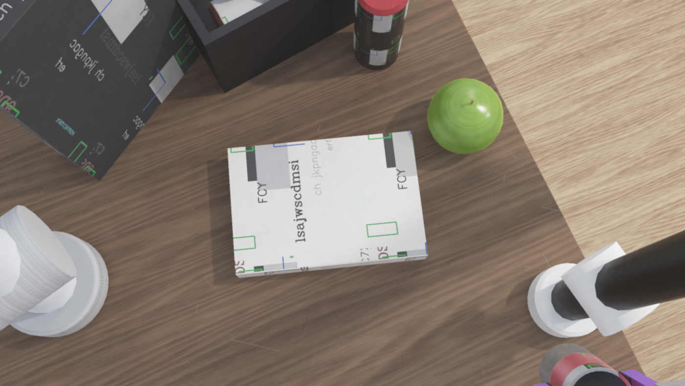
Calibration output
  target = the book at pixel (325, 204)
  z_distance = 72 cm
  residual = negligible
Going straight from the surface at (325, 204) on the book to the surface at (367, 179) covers 5.2 cm.
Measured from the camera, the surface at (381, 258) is 70.6 cm away.
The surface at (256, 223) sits 71.5 cm from the camera.
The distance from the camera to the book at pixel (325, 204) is 72 cm.
